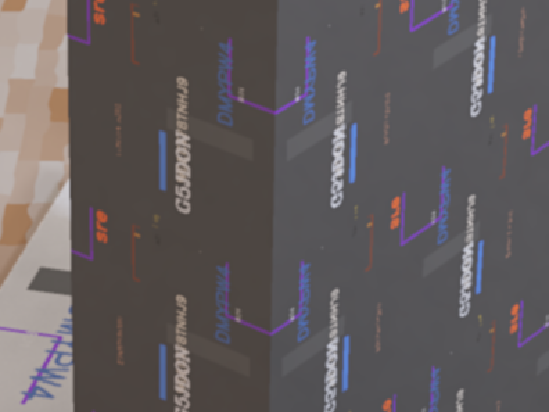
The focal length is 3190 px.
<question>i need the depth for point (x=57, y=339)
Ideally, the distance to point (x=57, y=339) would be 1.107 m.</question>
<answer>Its depth is about 0.915 m.</answer>
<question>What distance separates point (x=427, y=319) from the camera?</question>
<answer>That's 0.763 m.</answer>
